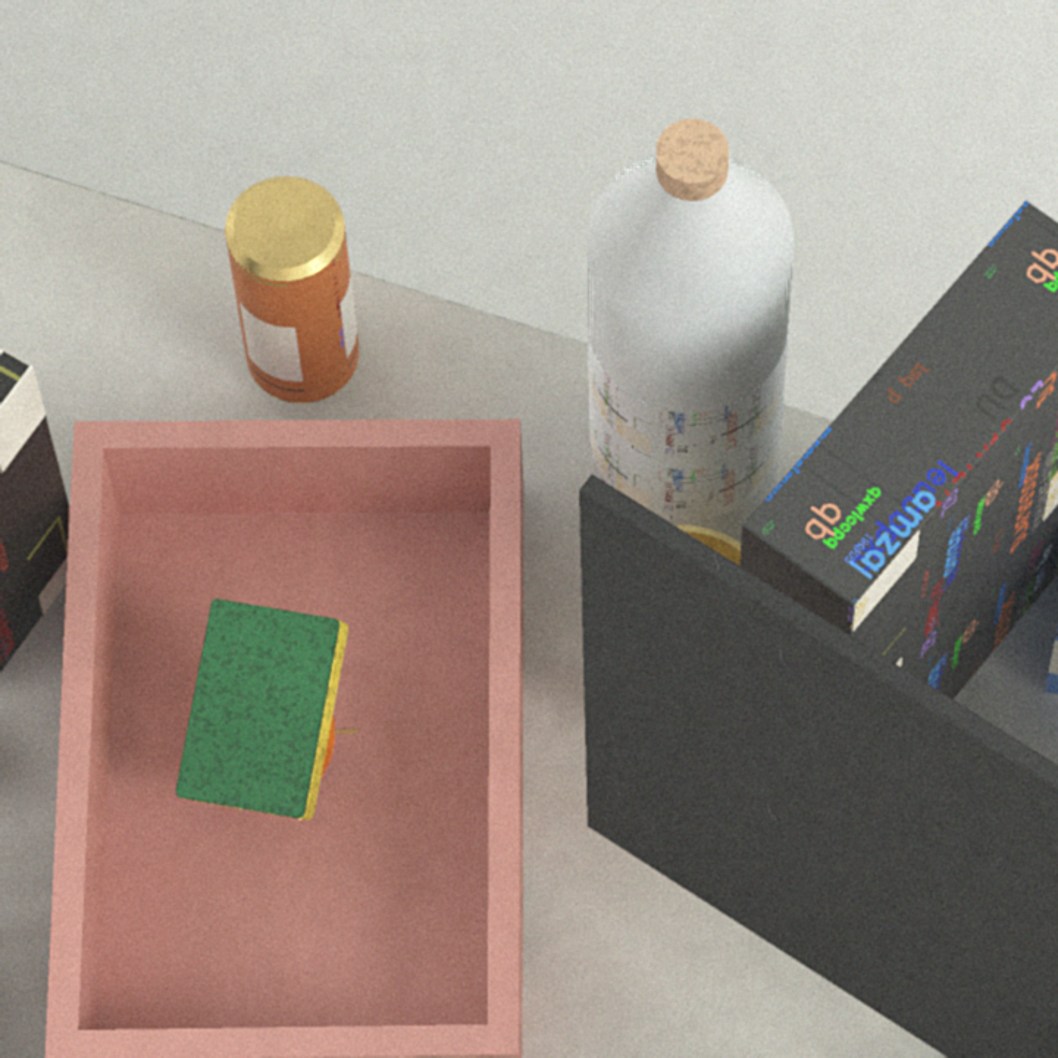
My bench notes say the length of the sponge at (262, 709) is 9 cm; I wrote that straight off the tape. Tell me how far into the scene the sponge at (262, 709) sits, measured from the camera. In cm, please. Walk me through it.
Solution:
True span: about 9.0 cm (from the question)
Opposite edges: (243, 808), (280, 609)
Span in the image = sqrt((280 - 243)^2 + (808 - 609)^2) = 202 px
Focal length: about 4710 px
Depth = focal length * true span / span in the image = 4710 * 9.0 / 202 = 209.9 cm
